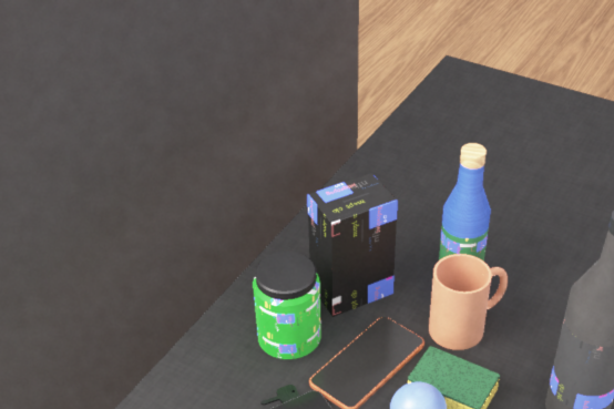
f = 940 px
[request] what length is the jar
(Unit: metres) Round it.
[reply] Probably 0.14 m.
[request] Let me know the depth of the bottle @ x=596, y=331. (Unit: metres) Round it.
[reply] Looks like 1.01 m.
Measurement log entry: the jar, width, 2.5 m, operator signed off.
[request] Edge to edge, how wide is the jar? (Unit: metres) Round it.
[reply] 2.5 m can't be right. It looks like about 0.08 m.
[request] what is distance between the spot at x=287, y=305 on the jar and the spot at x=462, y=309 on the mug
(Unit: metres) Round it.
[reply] Approximately 0.22 m.
